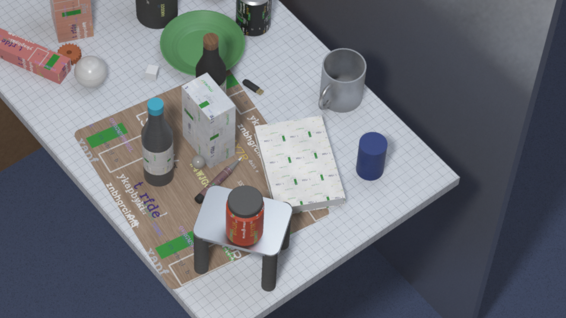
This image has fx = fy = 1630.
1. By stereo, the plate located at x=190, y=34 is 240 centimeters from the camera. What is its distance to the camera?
240 centimeters.
